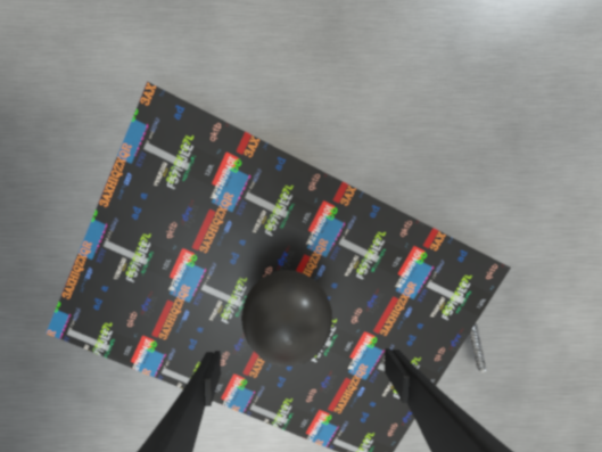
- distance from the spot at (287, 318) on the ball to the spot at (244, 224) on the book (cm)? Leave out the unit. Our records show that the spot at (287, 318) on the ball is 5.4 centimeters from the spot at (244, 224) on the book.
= 5.4
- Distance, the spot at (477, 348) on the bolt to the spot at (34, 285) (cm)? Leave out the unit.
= 26.9
